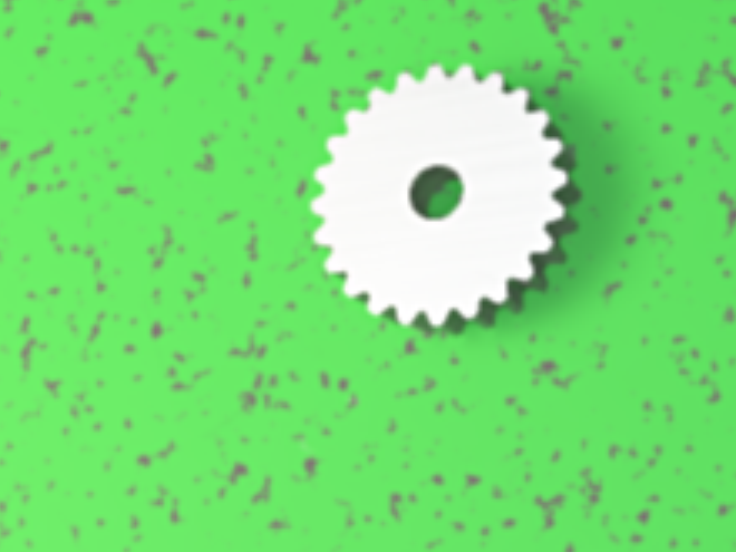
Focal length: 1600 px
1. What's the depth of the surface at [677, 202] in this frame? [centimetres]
Around 32 cm.
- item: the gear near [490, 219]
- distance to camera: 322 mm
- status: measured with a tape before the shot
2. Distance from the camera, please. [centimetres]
It's 32.2 cm.
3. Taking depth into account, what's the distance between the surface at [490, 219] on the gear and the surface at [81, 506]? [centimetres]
11.1 cm
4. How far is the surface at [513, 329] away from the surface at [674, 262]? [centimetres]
3.6 cm
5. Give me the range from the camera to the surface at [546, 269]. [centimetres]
32.8 cm.
